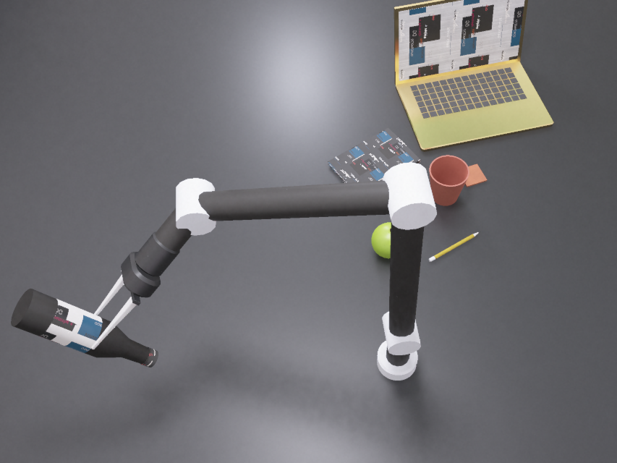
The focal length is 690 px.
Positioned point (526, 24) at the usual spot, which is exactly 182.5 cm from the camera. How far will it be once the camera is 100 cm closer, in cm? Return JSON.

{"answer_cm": 82.5}

